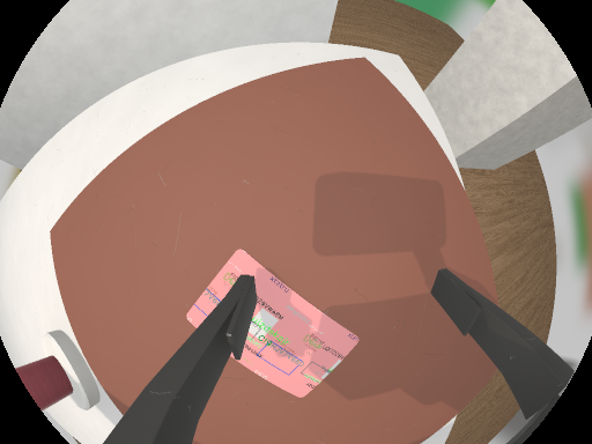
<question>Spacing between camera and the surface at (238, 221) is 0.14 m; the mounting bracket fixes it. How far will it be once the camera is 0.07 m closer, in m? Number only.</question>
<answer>0.07</answer>
